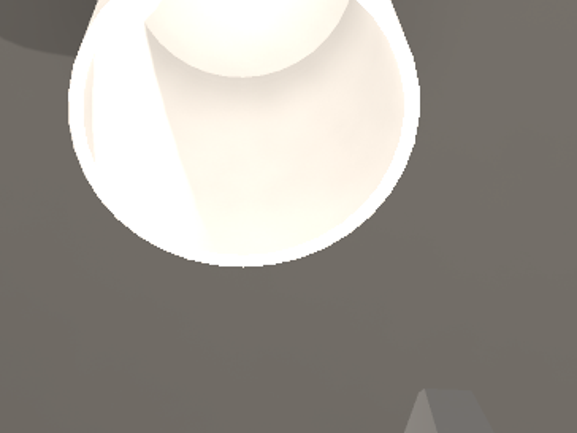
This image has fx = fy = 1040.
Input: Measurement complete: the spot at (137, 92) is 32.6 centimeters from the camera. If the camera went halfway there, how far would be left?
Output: That comes to 16.3 centimeters.
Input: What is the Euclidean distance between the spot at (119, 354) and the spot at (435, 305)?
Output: It comes to 13.8 centimeters.
